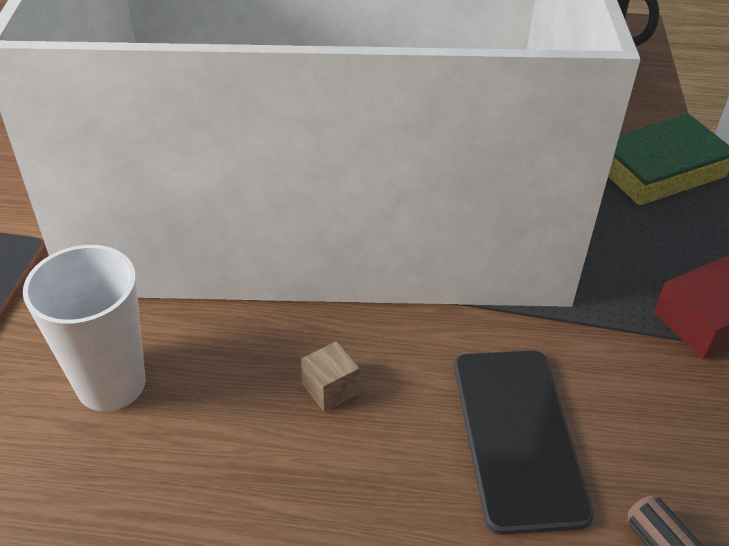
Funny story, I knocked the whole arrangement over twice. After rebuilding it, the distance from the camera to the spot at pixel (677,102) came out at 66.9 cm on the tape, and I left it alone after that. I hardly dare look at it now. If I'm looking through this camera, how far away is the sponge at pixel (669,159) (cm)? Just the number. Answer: 57.8
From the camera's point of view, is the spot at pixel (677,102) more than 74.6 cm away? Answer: No
